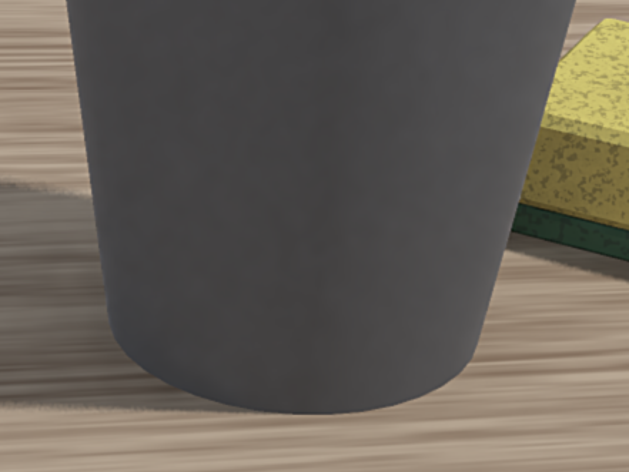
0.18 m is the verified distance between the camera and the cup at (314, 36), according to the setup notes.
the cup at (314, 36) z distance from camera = 0.18 m
